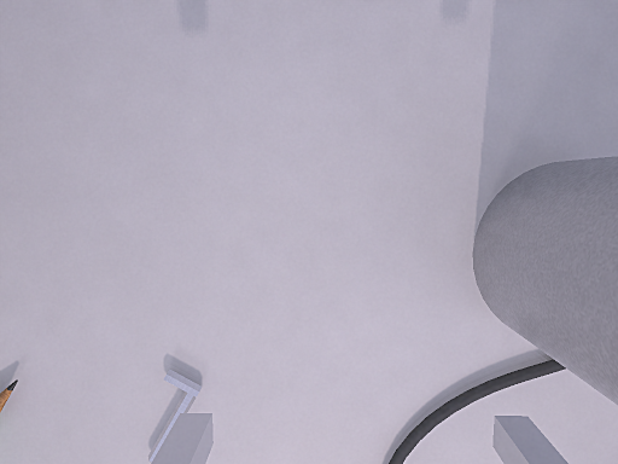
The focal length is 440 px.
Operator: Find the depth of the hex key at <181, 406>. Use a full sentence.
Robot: The range from the camera to the hex key at <181, 406> is 8.3 inches.
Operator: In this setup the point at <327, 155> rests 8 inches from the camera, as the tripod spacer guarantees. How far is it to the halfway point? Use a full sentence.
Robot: That would be 4 inches.
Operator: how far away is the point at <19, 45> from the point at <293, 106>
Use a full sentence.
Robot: The 3D distance between the point at <293, 106> and the point at <19, 45> comes to 4.9 inches.
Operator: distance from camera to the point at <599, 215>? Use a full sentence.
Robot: The point at <599, 215> is at a depth of 5 inches.
